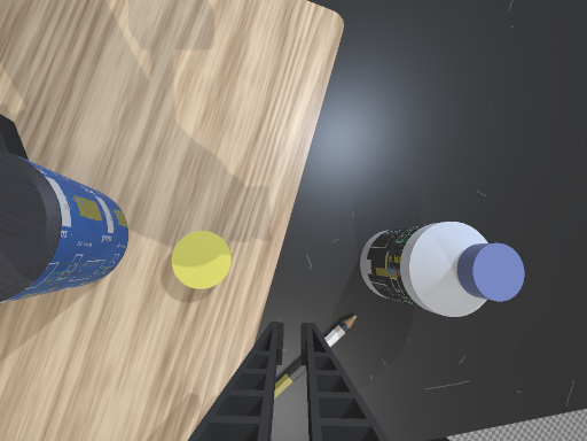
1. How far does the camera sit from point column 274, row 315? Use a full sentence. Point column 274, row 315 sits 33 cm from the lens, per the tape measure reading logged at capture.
The camera is separated from point column 274, row 315 by 33 cm.
